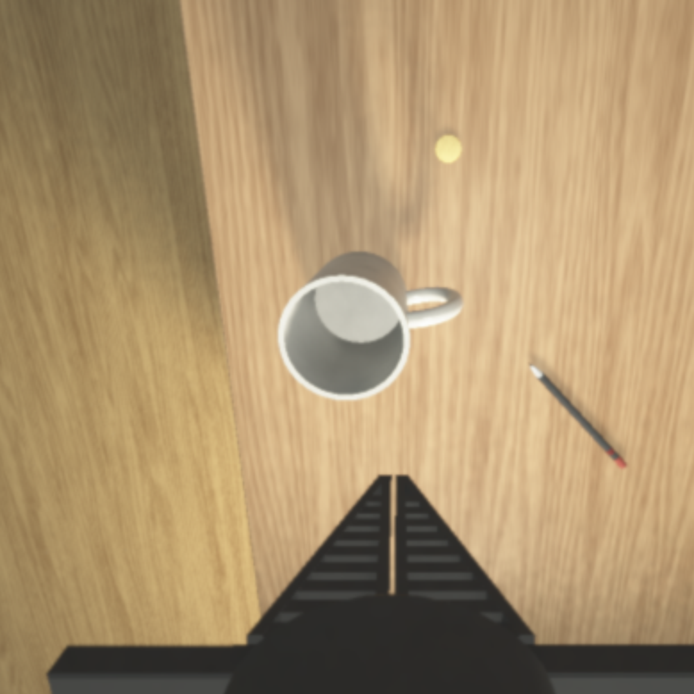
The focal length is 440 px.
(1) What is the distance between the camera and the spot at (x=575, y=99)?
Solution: about 27.4 cm
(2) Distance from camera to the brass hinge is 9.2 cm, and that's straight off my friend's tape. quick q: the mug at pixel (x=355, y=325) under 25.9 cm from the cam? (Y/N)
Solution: N
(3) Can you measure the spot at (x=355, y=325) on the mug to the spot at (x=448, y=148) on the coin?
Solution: about 14.7 cm
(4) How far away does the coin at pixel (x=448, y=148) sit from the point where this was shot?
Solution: about 29.5 cm
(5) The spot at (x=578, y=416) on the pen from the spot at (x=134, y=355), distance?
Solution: about 113.2 cm
